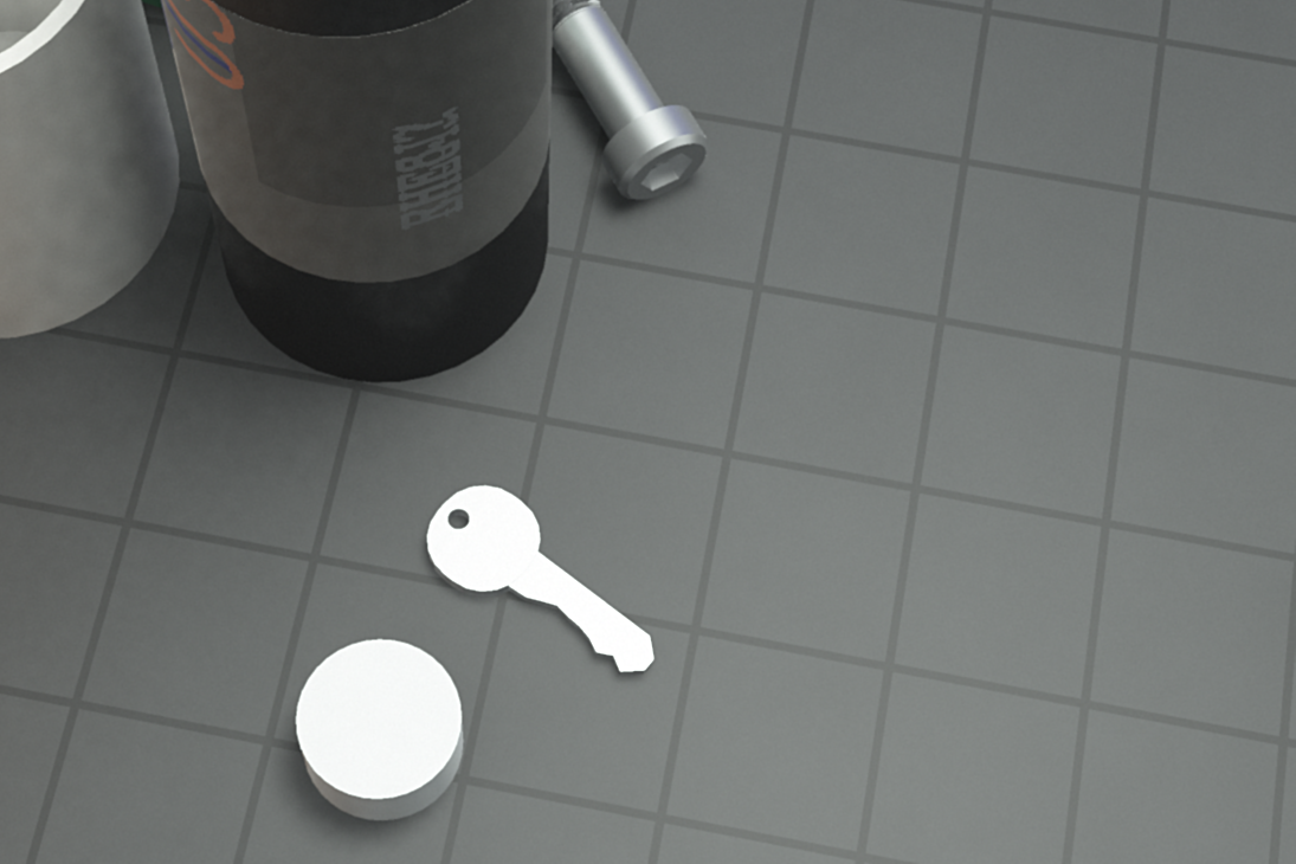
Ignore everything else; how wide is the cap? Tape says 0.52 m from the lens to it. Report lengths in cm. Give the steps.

Distance ≈ 52.0 cm (from the question)
Endpoints: (301, 749), (460, 710)
Apparent size = √((460 - 301)² + (749 - 710)²) = 164 px
Focal length ≈ 2580 px
Real size = distance · apparent size / focal length = 52.0 · 164 / 2580 = 3.3 cm
